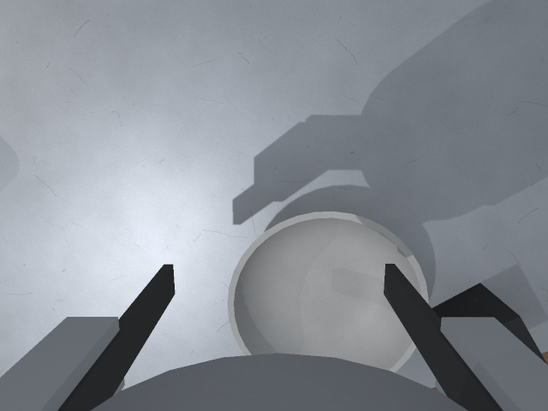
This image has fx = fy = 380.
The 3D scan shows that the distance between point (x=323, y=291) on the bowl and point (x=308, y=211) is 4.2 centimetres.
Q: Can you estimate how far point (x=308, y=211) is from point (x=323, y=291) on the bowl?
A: 4.2 centimetres
